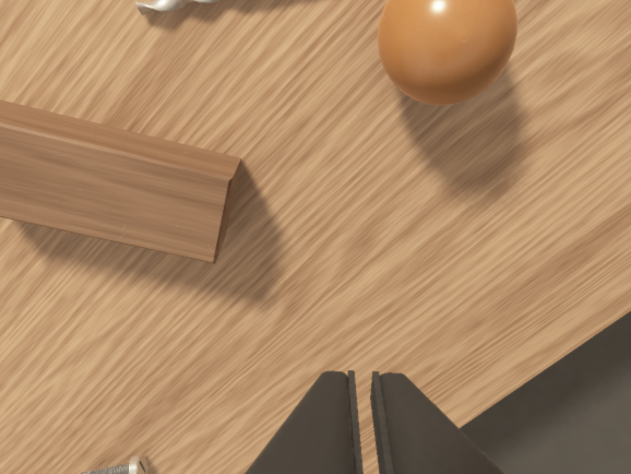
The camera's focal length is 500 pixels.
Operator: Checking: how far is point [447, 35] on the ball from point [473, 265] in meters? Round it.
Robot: 0.1m
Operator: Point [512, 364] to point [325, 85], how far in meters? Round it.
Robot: 0.15m
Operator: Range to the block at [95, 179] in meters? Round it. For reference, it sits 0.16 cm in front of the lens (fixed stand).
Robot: It looks closer to 0.16m, so I'd double-check that 0.16 cm.
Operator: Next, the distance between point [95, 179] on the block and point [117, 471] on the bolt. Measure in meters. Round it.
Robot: 0.15m
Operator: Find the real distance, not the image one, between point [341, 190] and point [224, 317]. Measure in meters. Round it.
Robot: 0.07m
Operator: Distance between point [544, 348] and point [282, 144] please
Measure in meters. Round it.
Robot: 0.14m
